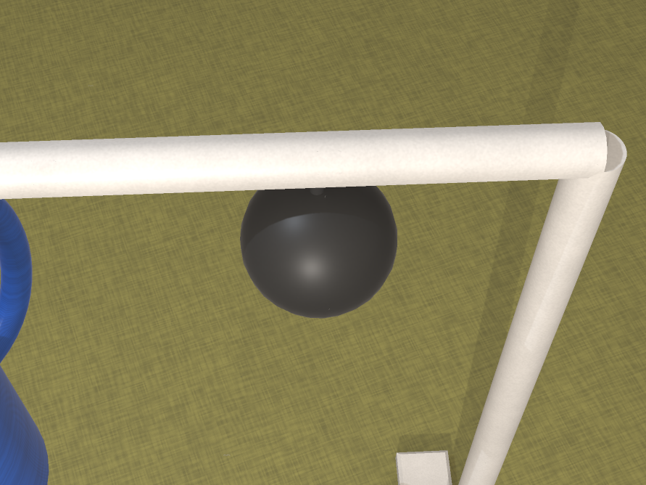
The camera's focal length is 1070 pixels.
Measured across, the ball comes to 4.1 centimetres.
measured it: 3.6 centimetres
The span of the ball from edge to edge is 3.6 centimetres.
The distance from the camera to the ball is 23.8 centimetres.
